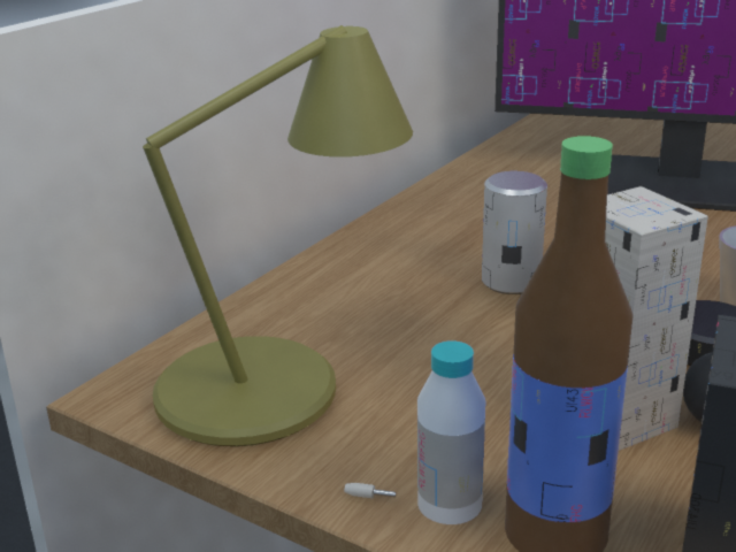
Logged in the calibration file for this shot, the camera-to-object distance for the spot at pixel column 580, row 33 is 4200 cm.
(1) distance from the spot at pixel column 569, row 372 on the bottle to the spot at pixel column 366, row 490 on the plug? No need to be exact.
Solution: Around 22 cm.
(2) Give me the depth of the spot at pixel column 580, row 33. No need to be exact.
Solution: I think there's been a mix-up: it looks like 128 cm, not 4200 cm.
